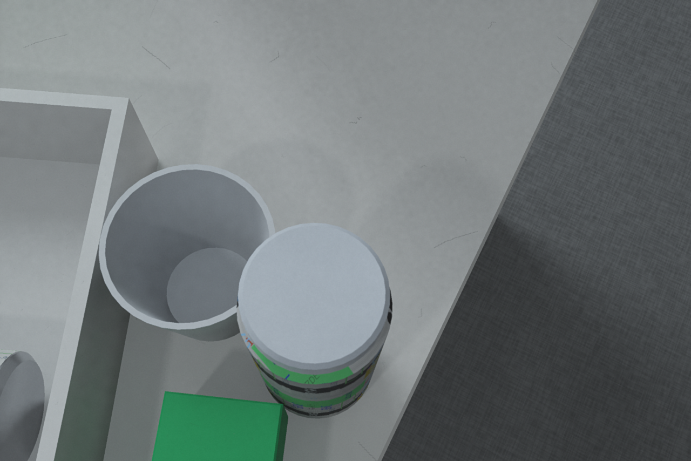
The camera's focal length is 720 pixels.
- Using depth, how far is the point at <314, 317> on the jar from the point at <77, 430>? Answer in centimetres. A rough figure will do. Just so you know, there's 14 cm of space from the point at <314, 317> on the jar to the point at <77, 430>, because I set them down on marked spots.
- 14 cm
